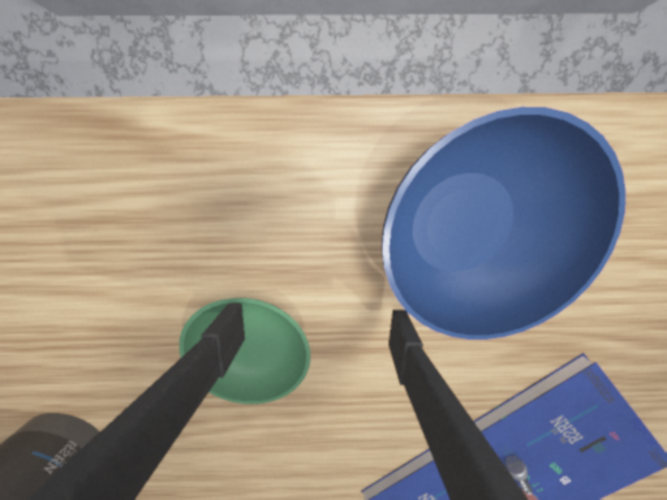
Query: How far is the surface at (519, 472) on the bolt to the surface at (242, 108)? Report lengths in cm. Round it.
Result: About 34 centimetres.
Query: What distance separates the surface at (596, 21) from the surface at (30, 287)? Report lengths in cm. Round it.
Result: About 121 centimetres.
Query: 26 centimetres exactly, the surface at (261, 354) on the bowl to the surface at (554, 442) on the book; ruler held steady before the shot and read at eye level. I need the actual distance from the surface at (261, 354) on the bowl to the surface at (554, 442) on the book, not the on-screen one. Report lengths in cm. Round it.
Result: 26 centimetres.
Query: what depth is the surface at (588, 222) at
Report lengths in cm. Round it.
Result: About 13 centimetres.
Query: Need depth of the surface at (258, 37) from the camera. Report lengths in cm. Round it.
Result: About 63 centimetres.
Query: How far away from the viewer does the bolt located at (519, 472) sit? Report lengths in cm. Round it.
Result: About 20 centimetres.
